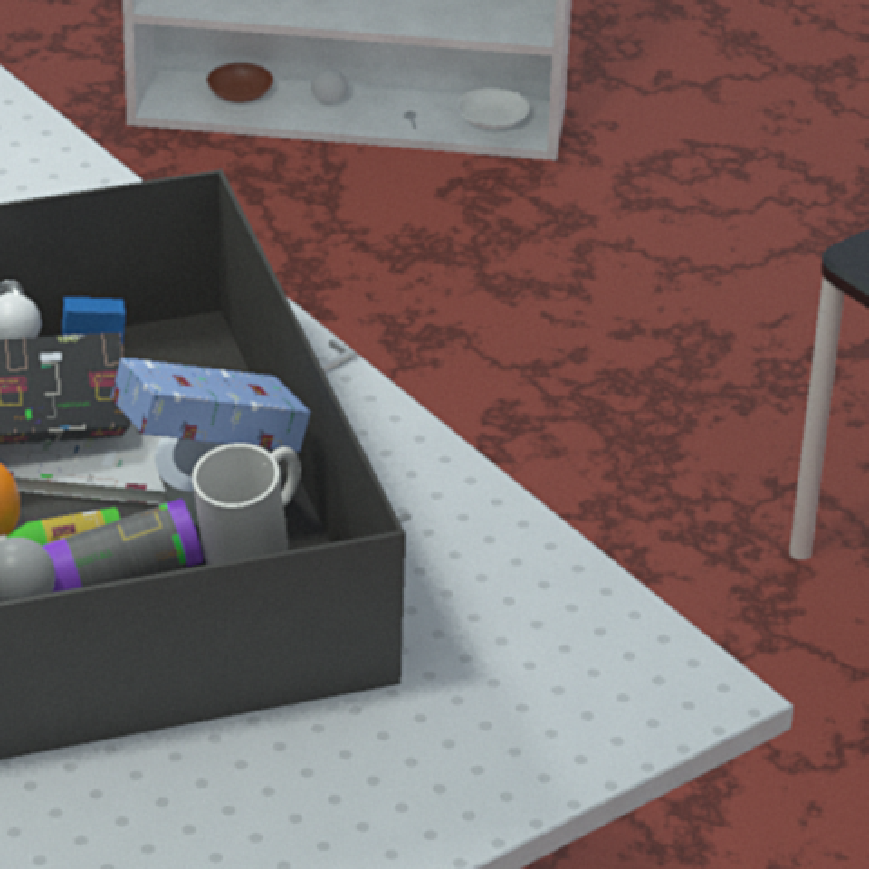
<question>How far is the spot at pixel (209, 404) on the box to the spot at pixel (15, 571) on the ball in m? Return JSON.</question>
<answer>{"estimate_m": 0.24}</answer>
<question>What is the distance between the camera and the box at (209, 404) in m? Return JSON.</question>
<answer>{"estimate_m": 2.91}</answer>
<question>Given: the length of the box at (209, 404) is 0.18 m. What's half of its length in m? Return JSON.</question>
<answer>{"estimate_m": 0.09}</answer>
